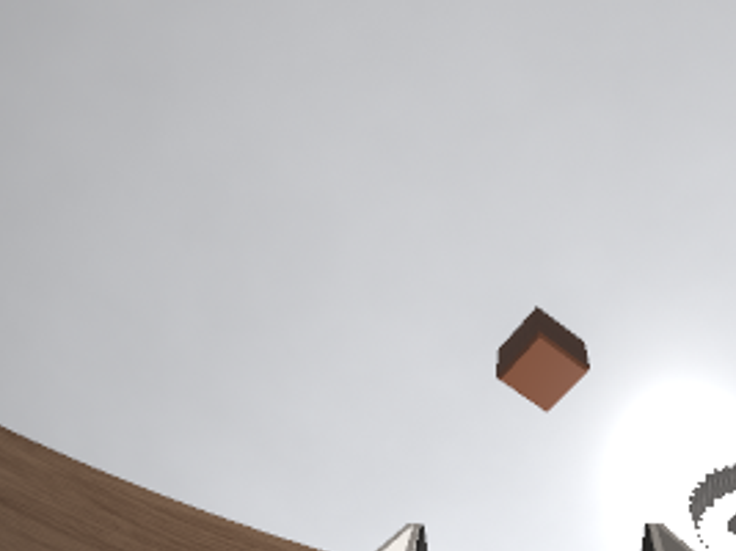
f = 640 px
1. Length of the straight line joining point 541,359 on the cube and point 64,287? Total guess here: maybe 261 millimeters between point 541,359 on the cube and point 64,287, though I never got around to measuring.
194 millimeters
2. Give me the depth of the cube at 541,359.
198 millimeters
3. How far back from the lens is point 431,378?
234 millimeters
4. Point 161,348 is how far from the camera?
255 millimeters
